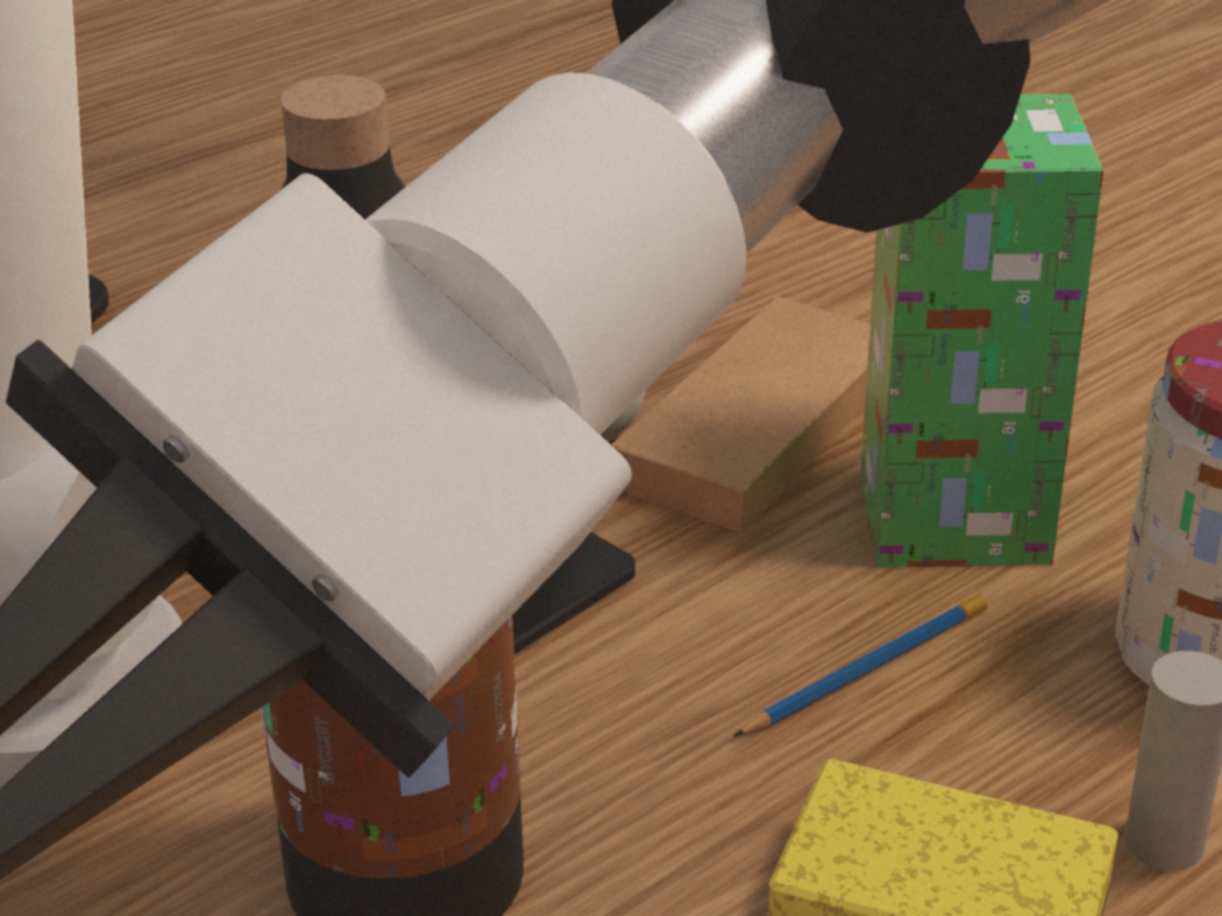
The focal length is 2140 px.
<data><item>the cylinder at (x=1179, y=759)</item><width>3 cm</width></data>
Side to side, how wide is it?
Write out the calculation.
Real size = 3.0 cm (given)
No estimate is needed, so the answer is 3.0 cm.
